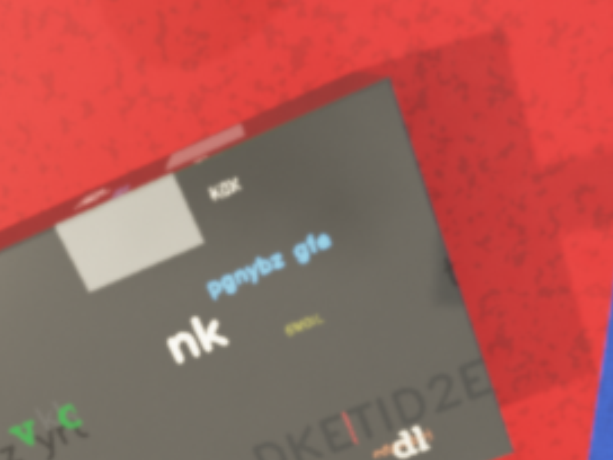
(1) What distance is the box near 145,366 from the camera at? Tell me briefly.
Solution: Approximately 19 centimetres.
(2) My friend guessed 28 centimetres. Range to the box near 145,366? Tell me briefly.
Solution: 19 centimetres.
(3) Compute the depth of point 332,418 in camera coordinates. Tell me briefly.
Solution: 20 centimetres from the camera.
